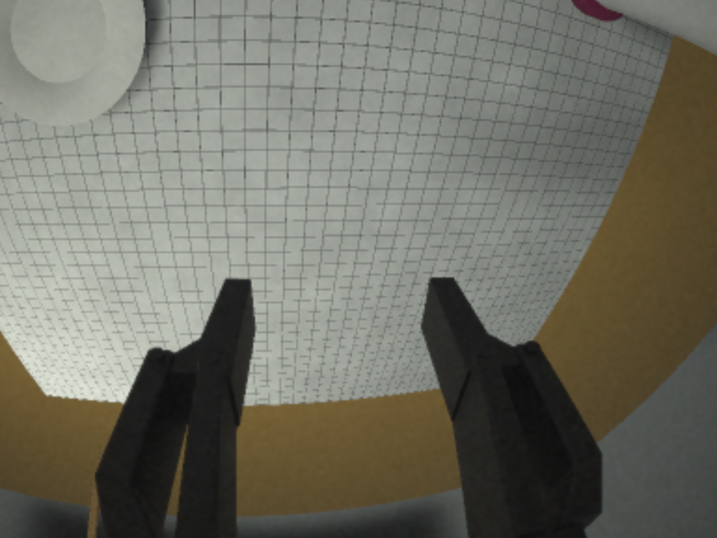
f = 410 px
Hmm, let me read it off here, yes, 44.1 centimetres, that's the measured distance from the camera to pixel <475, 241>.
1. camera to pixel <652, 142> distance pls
123.1 centimetres
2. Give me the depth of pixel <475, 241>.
44.1 centimetres
